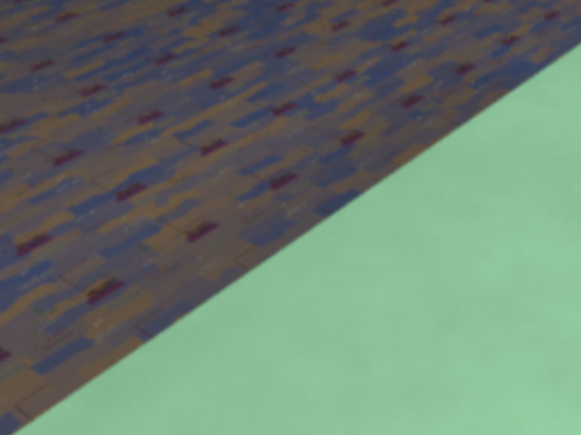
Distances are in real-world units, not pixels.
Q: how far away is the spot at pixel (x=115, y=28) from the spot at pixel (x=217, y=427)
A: 85 in.
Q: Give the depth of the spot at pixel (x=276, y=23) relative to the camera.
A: 90.2 in.
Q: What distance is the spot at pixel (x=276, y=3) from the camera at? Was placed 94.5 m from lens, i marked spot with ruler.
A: That 94.5 m doesn't fit this picture. I'd estimate 94.5 in.
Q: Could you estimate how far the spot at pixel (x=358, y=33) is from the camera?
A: 87.1 in.
